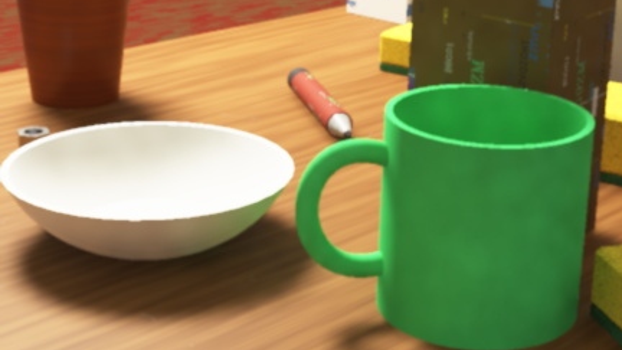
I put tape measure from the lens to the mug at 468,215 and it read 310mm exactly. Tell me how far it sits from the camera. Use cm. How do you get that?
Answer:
Depth ≈ 31.0 cm (as stated)
No estimate is needed, so the answer is 31.0 cm.
